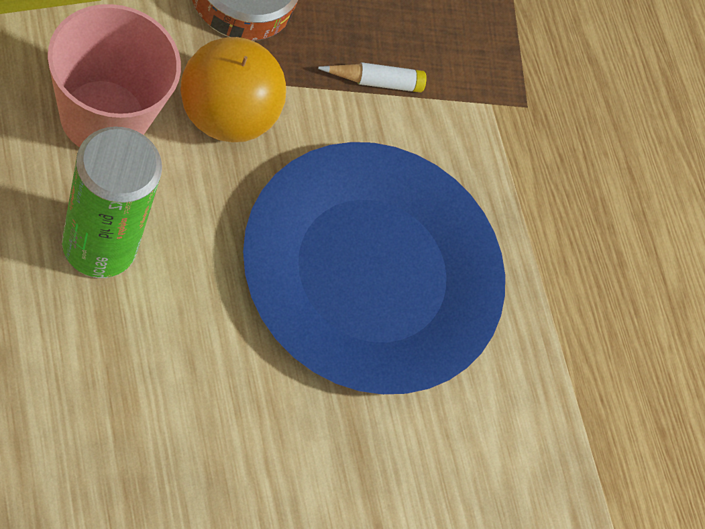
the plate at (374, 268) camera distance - 974 mm
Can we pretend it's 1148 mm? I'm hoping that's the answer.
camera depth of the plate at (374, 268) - 974 mm
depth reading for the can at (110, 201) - 800 mm
